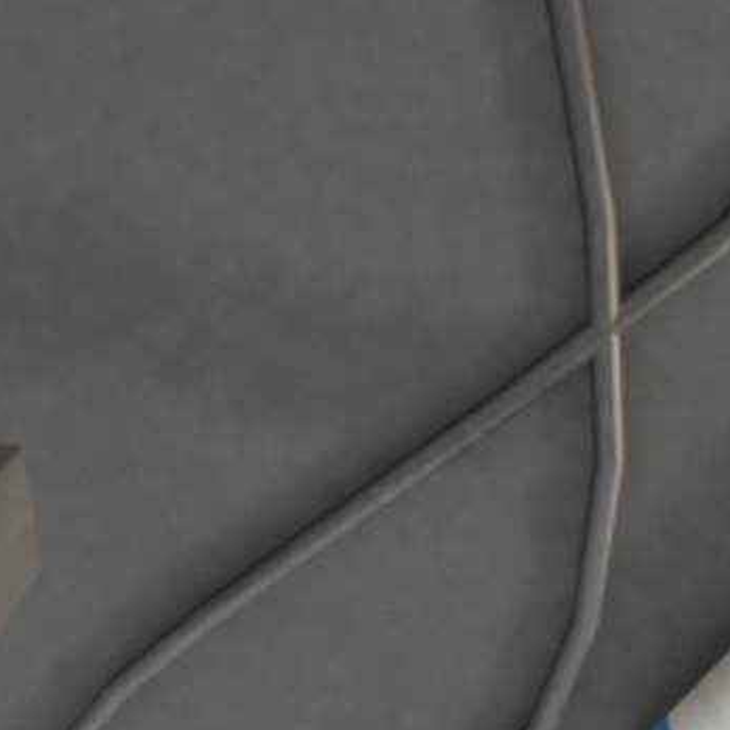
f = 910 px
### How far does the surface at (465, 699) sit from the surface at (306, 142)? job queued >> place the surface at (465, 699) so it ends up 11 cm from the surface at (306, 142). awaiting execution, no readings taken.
Roughly 9.5 cm in a straight line.

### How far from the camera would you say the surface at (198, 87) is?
Its depth is about 12 cm.

